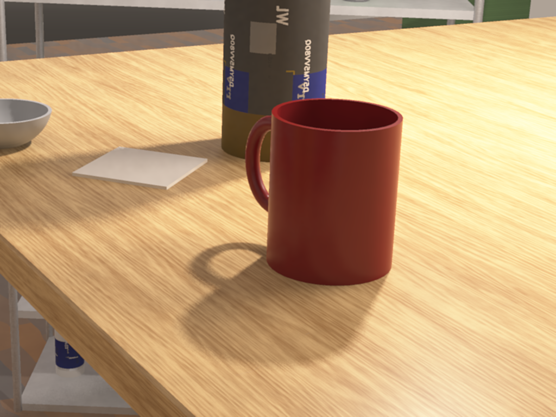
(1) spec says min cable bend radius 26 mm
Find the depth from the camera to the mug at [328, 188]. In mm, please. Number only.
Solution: 657
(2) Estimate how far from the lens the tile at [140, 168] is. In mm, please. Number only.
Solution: 880
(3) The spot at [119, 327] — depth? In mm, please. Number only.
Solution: 612
